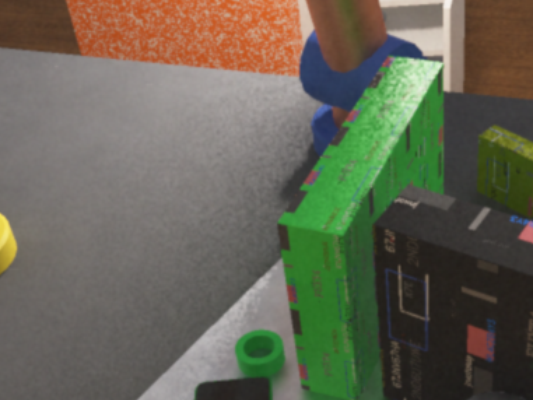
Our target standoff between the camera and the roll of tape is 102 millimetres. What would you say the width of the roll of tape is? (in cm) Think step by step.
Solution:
Distance from the camera ≈ 98.1 cm
Edge pixels: (237, 355), (283, 350)
Size in the image = √((283 − 237)² + (355 − 350)²) = 46 px
Focal length ≈ 990 px
True size = distance from the camera × size in the image / focal length = 98.1 × 46 / 990 = 4.6 cm
